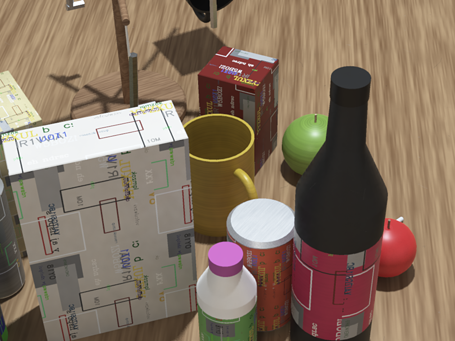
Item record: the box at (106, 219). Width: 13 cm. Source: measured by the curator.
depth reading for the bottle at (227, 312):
69.5 cm
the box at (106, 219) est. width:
13 cm
